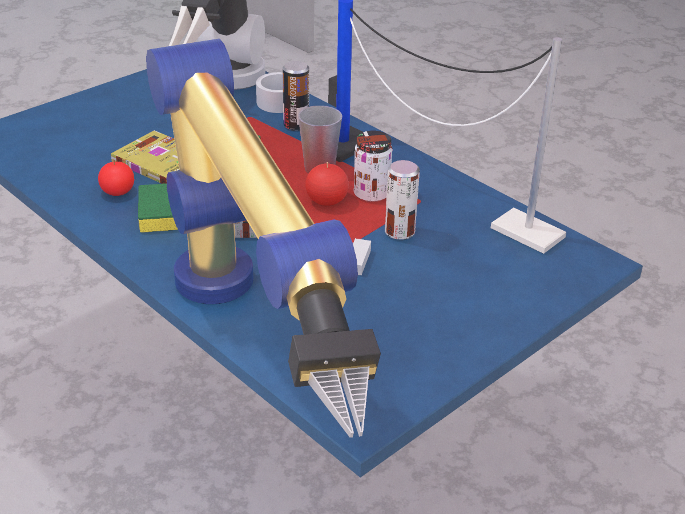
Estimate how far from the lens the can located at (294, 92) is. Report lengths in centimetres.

200 cm

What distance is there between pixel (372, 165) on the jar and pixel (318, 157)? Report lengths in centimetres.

14 cm

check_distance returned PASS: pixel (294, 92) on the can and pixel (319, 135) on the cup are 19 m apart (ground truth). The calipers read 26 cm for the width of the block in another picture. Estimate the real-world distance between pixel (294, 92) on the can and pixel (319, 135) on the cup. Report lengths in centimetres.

19 m can't be right. It looks like about 19 cm.

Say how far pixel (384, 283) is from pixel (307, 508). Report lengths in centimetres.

75 cm

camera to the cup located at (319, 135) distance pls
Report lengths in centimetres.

184 cm

